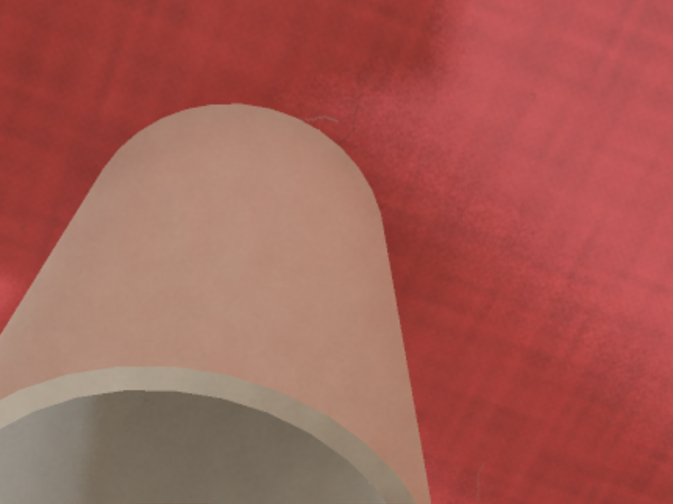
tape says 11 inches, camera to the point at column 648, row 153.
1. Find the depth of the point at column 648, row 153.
11 inches.
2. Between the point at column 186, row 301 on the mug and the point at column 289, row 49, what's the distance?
I get 4.9 inches.
